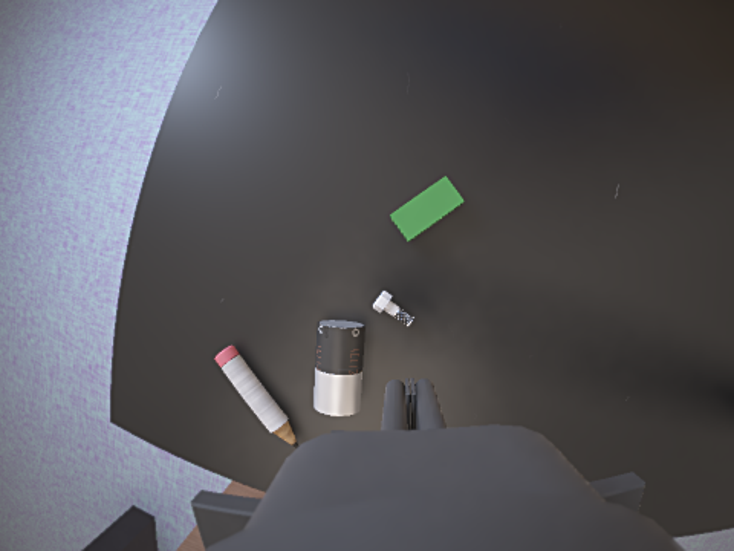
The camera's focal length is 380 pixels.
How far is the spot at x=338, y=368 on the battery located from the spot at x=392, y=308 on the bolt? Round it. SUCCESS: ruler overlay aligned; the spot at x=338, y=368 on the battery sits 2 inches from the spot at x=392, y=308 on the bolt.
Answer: I get 2 inches.
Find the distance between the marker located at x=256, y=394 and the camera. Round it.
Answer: Depth: 10 inches.
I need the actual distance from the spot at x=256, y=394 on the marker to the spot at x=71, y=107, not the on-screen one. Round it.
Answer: I get 57 inches.
